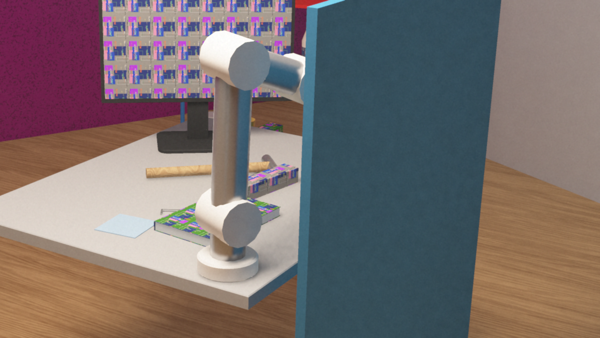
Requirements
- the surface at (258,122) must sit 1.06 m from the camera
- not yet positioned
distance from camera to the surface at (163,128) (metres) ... 5.28
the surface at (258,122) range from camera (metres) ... 5.44
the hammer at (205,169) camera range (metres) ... 2.53
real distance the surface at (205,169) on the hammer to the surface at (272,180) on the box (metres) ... 0.19
